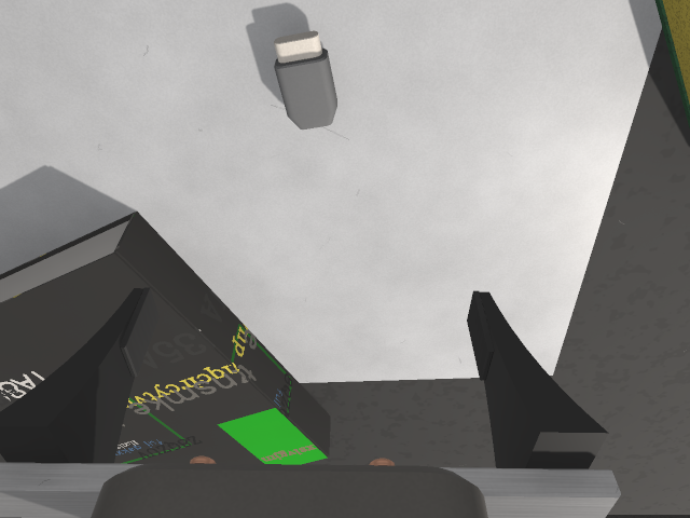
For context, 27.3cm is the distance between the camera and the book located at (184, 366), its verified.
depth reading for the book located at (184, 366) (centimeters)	27.3
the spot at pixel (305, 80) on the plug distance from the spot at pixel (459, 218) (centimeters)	9.6
